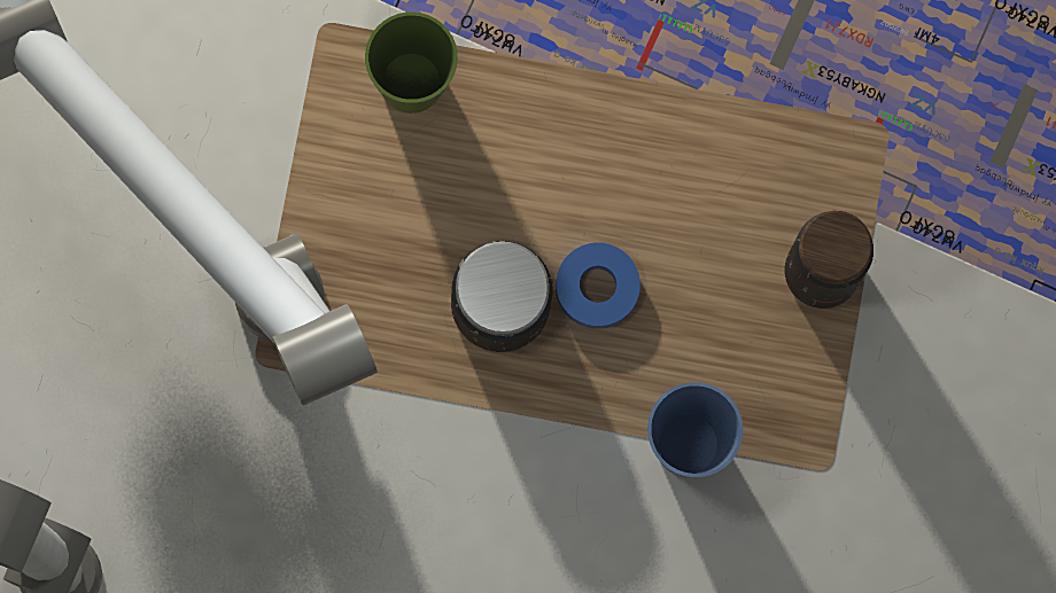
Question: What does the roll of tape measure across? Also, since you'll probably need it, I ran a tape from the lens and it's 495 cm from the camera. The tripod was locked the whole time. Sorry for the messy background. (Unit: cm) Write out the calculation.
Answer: Depth = 495.0 cm (from the question)
Opposite edges: (556, 286), (639, 286)
Span in pixels = 639 − 556 = 83 px
Focal length ≈ 4760 px
Physical span = depth × span in pixels / focal length = 495.0 × 83 / 4760 = 8.6 cm
